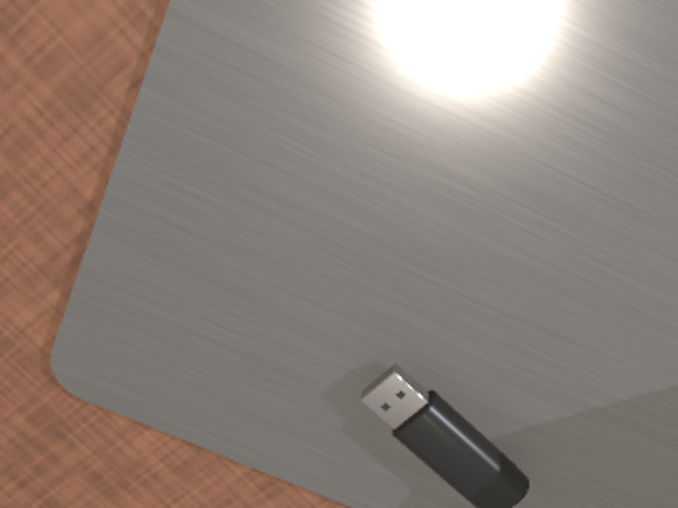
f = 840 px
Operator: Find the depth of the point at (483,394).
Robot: Around 21.1 cm
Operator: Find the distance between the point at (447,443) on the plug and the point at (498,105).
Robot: Around 8.4 cm
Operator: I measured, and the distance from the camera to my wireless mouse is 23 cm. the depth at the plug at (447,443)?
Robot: Around 20.7 cm
